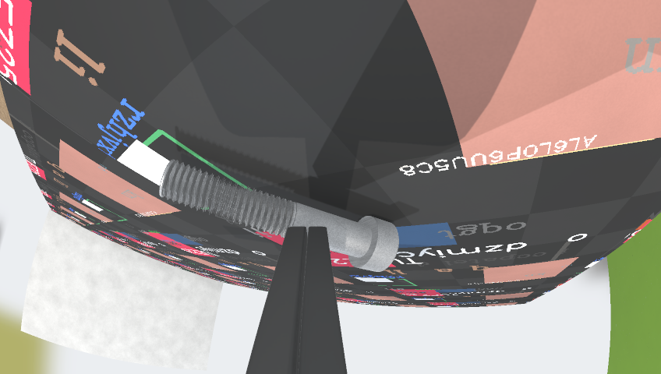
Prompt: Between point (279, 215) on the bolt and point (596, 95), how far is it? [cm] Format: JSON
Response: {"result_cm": 11}

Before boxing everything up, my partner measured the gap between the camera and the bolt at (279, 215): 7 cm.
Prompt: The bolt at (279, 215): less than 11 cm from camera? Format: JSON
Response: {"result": true}

